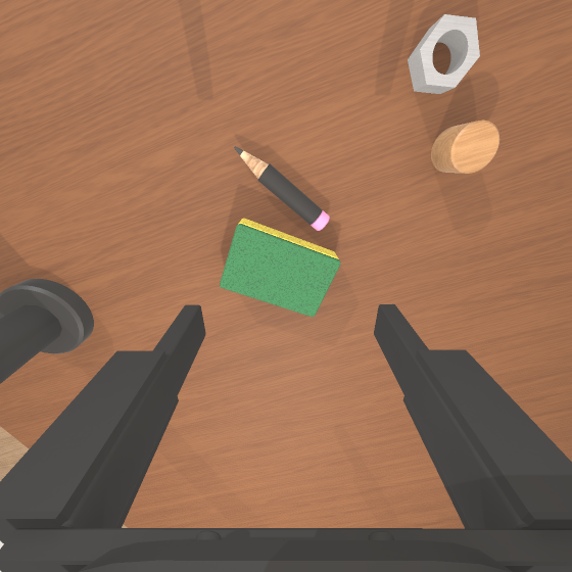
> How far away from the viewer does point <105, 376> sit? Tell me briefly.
The distance from the camera to point <105, 376> is 93 millimeters.
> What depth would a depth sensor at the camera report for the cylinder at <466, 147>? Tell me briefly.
Seen from the camera, the cylinder at <466, 147> lies at a depth of 196 millimeters.
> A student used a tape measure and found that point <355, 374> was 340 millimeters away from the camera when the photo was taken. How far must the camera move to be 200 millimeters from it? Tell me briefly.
Going by the figure you gave, it's 140 millimeters.
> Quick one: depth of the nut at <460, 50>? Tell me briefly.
The distance from the camera to the nut at <460, 50> is 187 millimeters.
